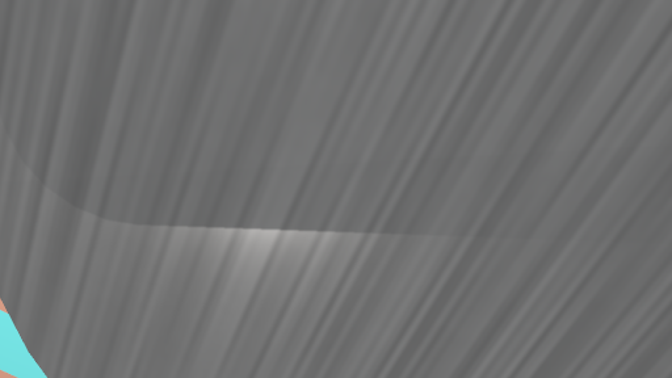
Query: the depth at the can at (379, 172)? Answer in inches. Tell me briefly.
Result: Roughly 0.8 in from the viewpoint.
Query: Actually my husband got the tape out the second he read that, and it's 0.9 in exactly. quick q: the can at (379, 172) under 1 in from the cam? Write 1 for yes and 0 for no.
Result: 1
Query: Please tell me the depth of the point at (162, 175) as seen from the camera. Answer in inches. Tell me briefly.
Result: 1 in from the camera.
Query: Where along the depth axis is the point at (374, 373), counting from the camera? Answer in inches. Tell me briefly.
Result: 1.1 in.
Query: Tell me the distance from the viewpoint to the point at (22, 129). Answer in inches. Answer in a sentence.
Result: That's 1 in.
